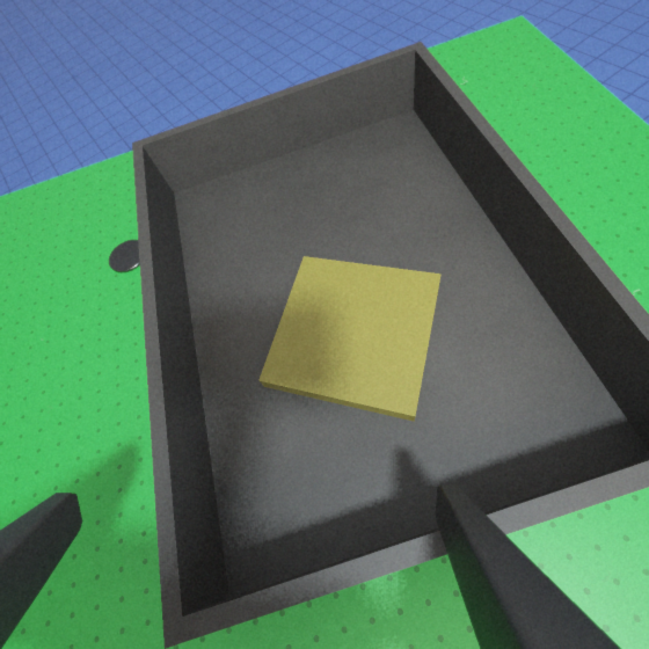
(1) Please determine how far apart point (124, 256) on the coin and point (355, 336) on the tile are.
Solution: about 14.9 centimeters
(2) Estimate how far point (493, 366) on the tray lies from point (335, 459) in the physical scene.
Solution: about 7.5 centimeters
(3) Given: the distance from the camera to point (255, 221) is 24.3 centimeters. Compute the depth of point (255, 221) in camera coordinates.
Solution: 24.3 centimeters
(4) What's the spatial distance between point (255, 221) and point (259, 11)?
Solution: about 27.3 centimeters
